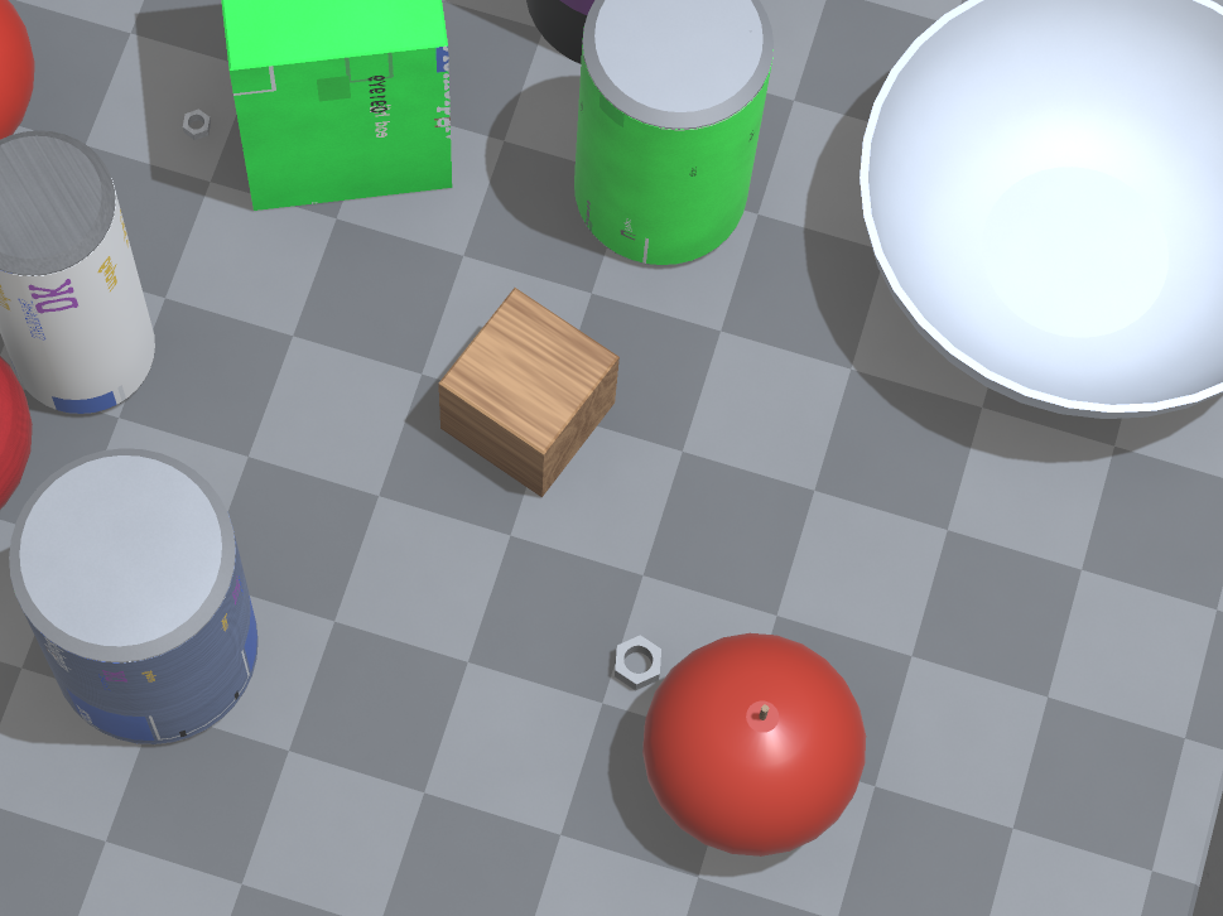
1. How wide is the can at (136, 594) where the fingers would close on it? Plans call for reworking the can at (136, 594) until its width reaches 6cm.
About 7.1cm across.
